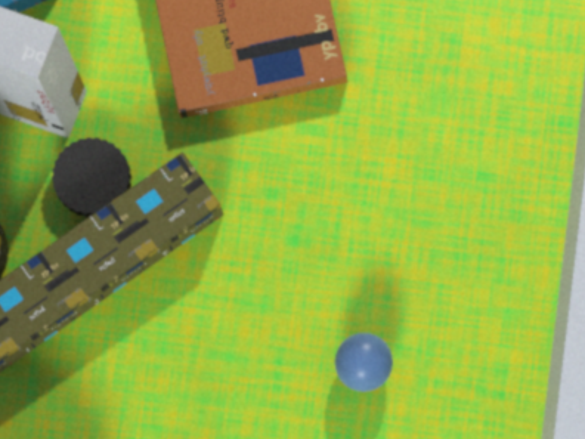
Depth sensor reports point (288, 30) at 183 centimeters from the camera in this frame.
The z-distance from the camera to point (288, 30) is 183 centimeters.
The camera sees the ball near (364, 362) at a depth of 177 centimeters.
